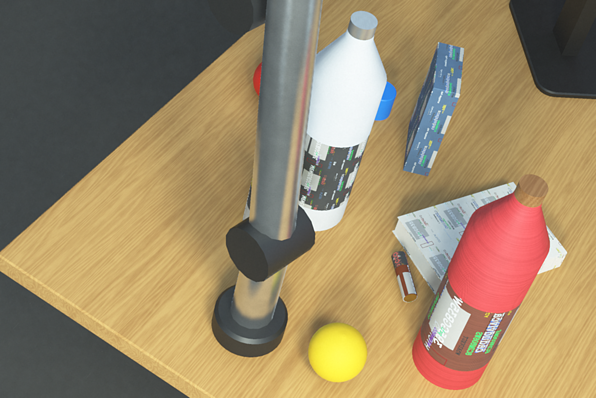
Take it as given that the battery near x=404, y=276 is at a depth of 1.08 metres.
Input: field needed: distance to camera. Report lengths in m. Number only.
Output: 1.08
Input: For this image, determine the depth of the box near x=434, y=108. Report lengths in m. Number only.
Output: 1.12
